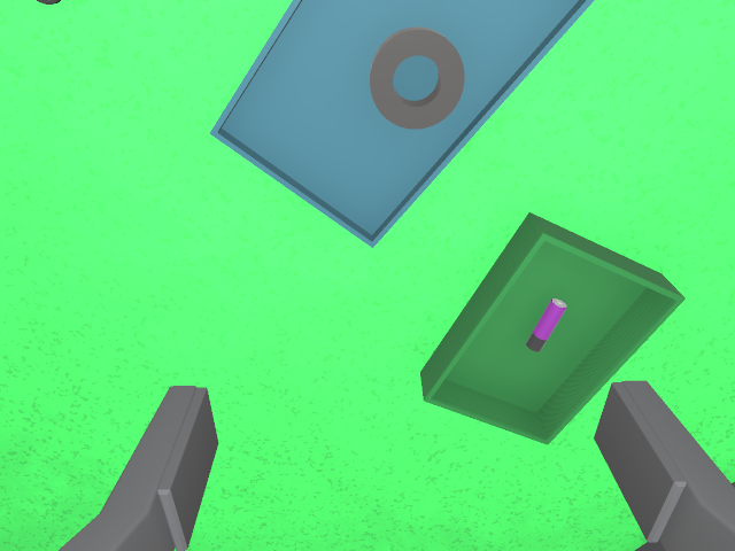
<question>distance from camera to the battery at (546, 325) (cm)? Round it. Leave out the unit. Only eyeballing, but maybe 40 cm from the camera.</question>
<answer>44</answer>
